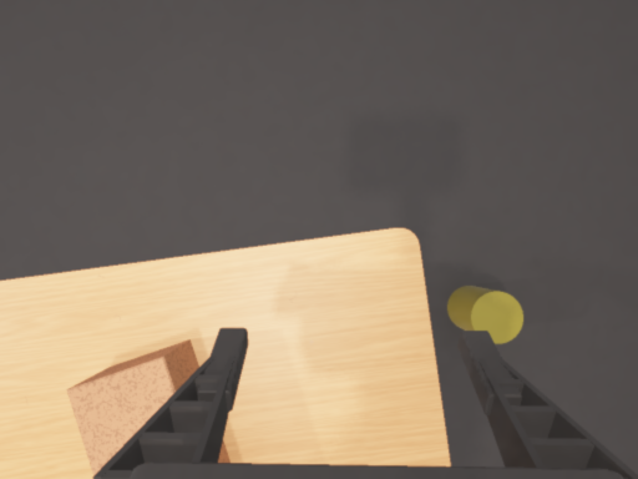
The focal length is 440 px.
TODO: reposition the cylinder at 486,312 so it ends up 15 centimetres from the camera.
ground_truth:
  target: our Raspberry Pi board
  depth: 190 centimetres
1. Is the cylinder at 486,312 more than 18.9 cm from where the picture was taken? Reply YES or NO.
YES
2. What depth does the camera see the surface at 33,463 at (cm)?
26.4 cm
